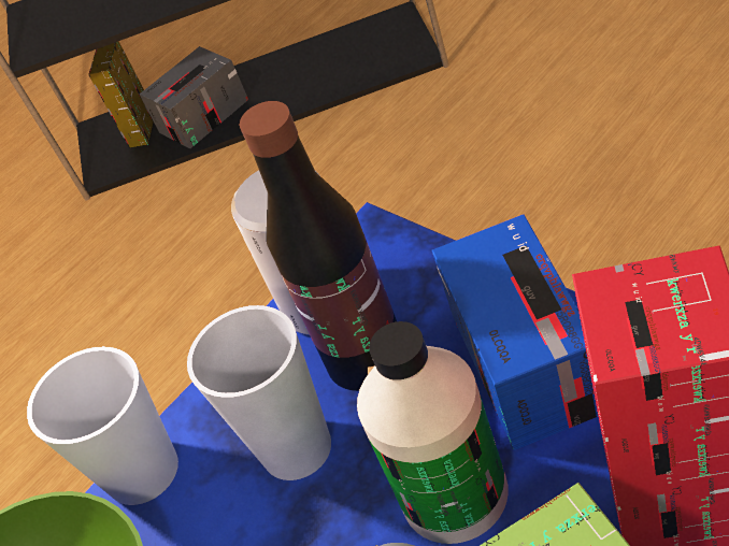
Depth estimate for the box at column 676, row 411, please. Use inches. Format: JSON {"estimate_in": 20.6}
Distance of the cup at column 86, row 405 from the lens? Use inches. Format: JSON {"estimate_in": 30.2}
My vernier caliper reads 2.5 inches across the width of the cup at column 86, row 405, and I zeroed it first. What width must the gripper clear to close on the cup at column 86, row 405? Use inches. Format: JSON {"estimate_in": 2.5}
